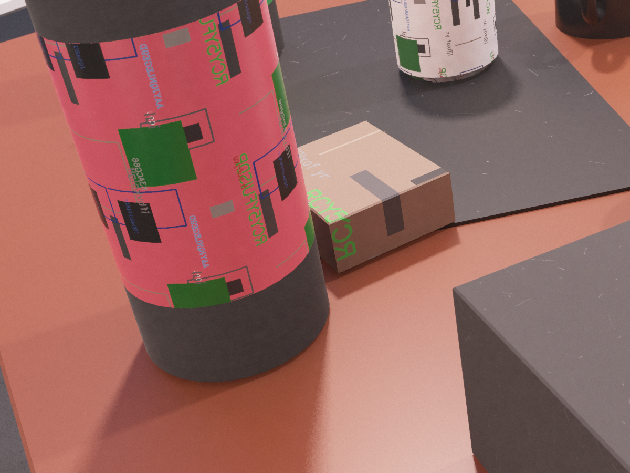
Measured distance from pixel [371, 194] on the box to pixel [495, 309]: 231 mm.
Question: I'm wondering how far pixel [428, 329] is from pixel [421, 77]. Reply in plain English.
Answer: Straight line: 347 mm.

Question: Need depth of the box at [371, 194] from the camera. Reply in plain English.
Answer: The camera is 615 mm from the box at [371, 194].

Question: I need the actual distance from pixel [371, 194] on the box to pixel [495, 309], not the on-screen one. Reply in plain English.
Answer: 231 mm, going by the figure you gave.

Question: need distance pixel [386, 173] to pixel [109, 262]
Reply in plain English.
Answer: Straight line: 213 mm.

